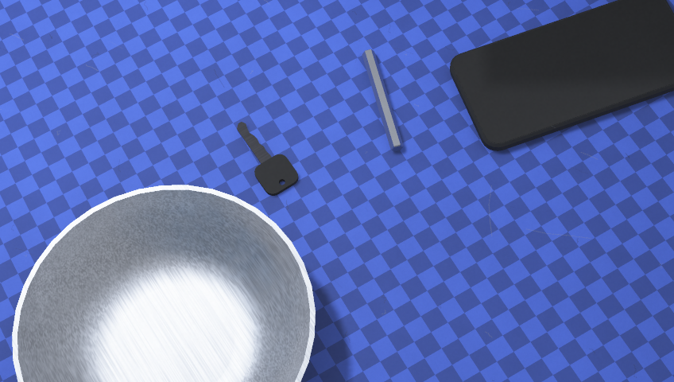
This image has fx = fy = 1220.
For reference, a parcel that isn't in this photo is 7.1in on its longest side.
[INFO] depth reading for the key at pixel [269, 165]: 30.3in
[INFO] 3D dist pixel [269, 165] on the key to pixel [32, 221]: 6in
